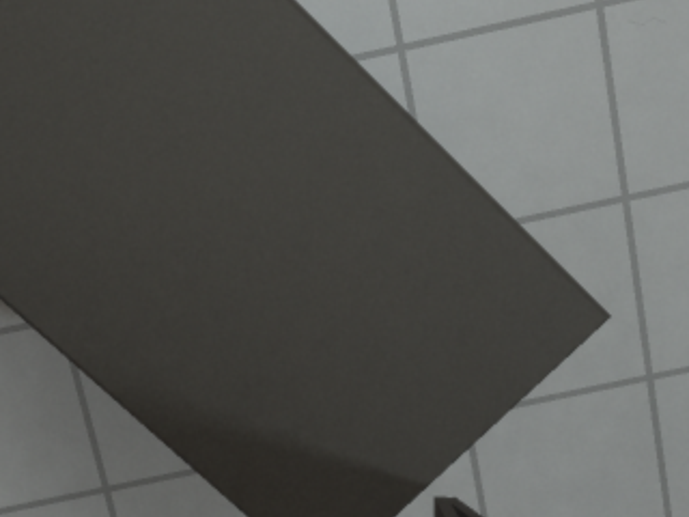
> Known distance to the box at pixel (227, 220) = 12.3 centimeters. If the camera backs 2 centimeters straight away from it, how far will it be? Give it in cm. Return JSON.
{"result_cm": 14.3}
